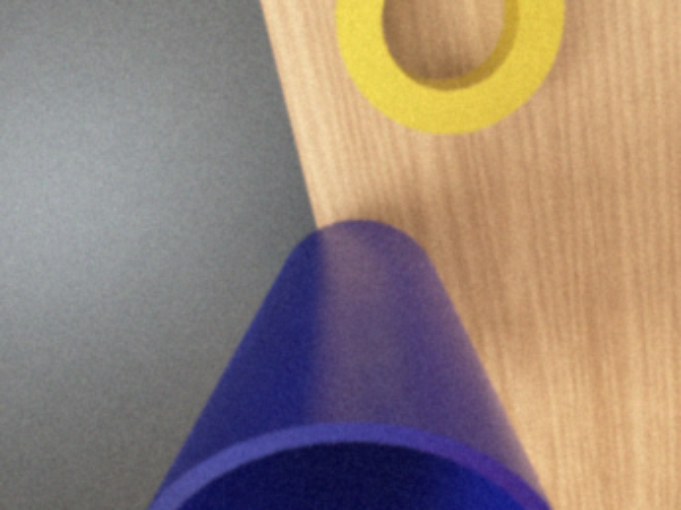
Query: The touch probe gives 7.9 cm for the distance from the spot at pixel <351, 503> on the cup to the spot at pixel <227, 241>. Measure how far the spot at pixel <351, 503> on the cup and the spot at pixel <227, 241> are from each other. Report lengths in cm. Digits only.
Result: 7.9
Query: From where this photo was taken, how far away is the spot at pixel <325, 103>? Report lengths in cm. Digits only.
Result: 18
